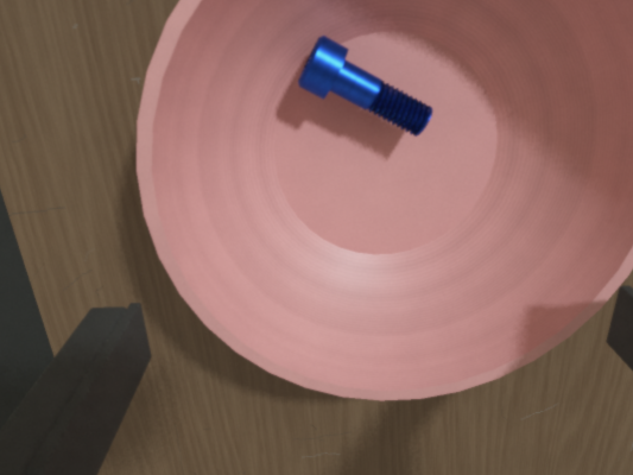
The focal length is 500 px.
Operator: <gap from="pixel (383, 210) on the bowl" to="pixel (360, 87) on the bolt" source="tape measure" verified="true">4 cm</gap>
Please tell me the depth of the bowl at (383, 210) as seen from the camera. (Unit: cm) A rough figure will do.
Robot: 15 cm
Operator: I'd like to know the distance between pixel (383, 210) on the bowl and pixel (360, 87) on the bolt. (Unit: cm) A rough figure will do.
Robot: 4 cm
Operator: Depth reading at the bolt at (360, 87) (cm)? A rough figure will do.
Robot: 12 cm
